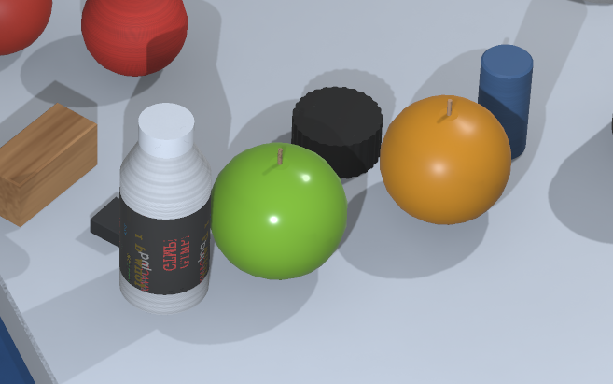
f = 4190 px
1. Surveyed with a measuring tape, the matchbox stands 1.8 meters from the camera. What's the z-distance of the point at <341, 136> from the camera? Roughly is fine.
2.4 meters
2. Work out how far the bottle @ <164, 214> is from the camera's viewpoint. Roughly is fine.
2.2 meters
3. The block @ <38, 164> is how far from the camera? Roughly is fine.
2.3 meters
